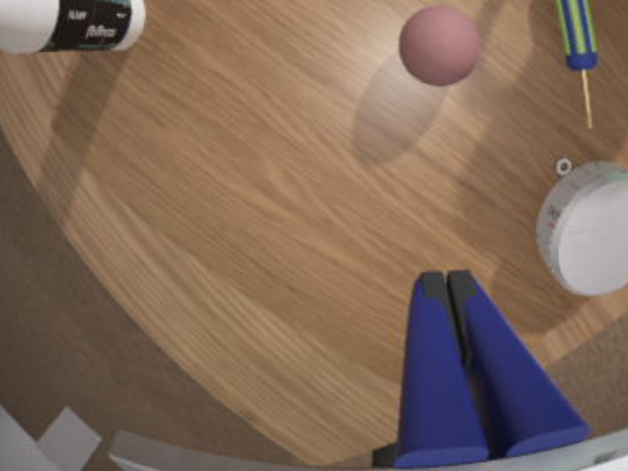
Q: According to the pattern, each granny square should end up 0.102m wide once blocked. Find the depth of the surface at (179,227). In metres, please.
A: roughly 0.273m
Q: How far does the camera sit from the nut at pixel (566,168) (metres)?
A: roughly 0.194m
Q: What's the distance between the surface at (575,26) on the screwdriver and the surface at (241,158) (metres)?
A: roughly 0.216m
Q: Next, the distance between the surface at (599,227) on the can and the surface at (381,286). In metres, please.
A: roughly 0.146m
